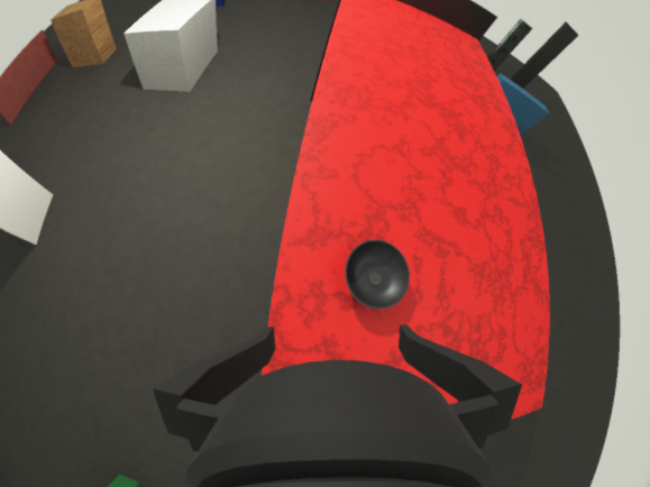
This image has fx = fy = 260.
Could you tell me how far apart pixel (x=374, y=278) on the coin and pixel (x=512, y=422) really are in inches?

77.5

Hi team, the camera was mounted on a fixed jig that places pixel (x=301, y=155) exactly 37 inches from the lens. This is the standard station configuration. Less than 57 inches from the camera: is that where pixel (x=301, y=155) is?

yes

